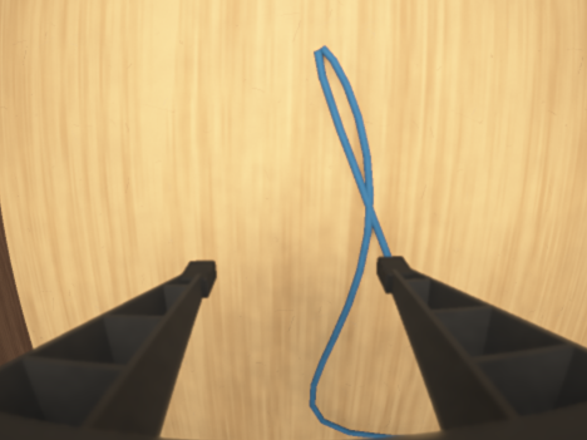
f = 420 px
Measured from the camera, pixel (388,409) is 247 mm away.
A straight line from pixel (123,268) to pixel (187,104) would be 101 mm long.
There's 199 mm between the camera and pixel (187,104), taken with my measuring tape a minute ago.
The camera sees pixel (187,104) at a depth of 199 mm.
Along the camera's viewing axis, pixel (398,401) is 245 mm out.
